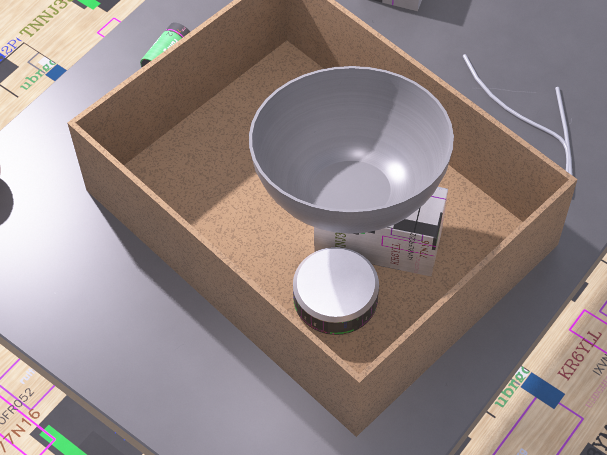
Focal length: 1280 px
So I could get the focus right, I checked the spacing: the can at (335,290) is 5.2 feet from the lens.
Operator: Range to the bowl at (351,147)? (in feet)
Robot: 5.3 feet
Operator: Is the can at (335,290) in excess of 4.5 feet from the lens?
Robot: Yes
